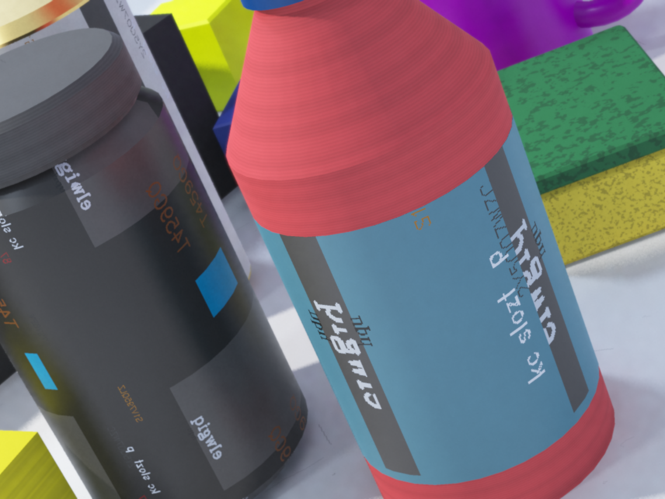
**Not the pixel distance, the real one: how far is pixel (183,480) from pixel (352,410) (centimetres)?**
~5.7 centimeters

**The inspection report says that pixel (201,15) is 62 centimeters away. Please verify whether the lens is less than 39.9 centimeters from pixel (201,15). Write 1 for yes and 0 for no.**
0

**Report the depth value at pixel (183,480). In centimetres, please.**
~35.9 centimeters

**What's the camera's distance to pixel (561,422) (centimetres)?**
~32.3 centimeters

